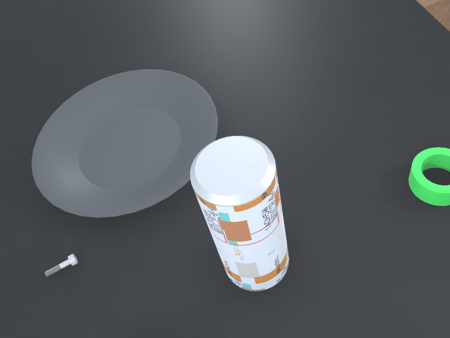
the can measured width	5 cm
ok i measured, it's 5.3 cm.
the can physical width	5.3 cm
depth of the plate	52.6 cm
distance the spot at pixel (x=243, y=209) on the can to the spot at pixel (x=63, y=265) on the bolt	22.6 cm
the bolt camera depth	44.2 cm
